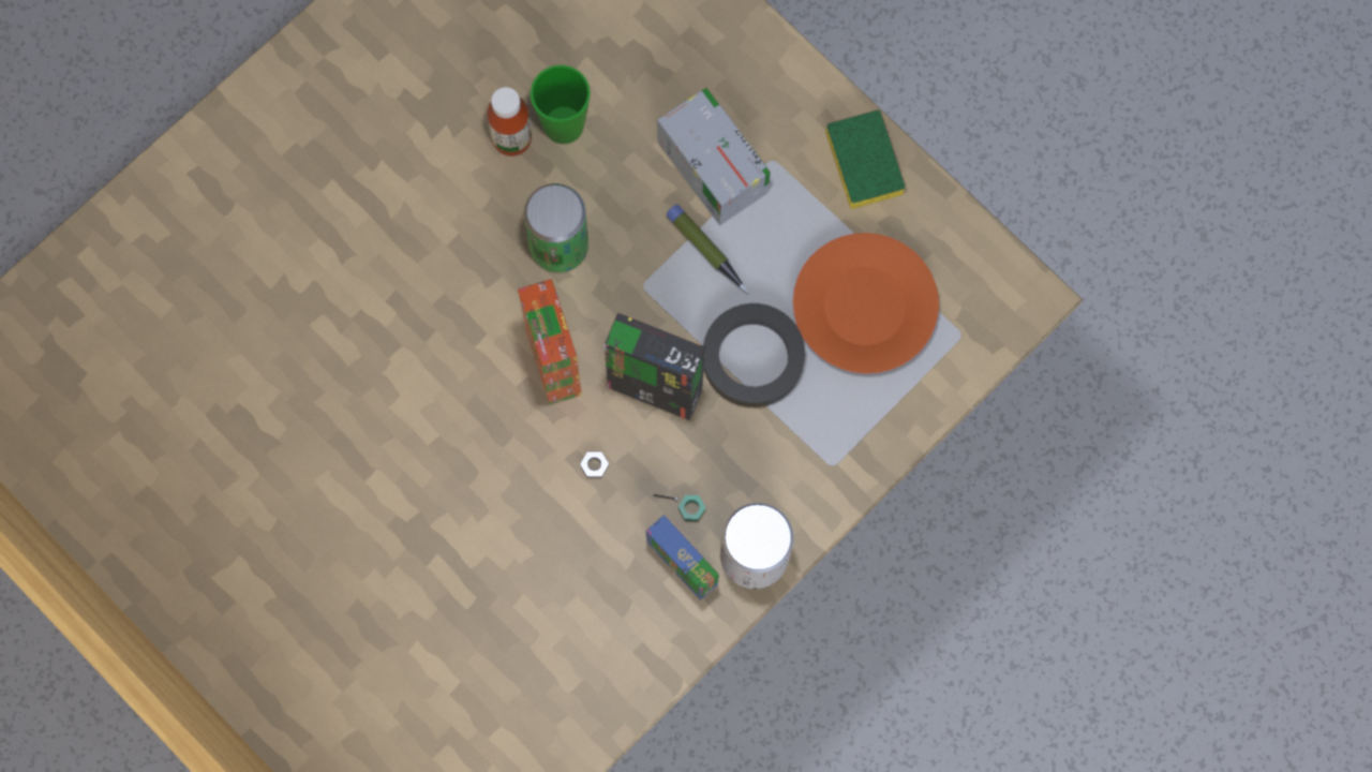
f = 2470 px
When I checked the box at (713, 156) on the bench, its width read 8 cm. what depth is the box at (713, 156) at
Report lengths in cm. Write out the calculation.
Actual size ≈ 8.0 cm, as given
Endpoints: (684, 178), (742, 134)
Size in pixels = √((742 − 684)² + (178 − 134)²) = 73 px
Distance from the camera = focal length × actual size ÷ size in pixels = 2470 × 8.0 ÷ 73 = 270.7 cm
